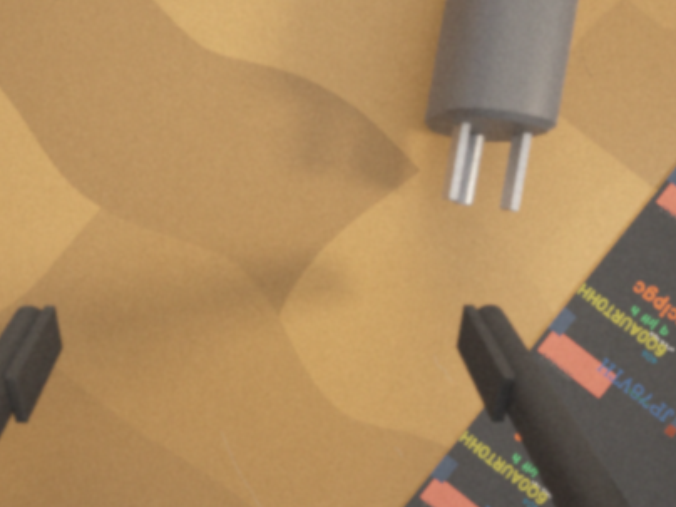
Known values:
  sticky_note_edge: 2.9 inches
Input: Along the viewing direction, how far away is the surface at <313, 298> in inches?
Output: It's about 5.8 inches away.
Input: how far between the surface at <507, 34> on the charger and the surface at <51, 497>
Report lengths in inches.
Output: Looks like 6.1 inches.
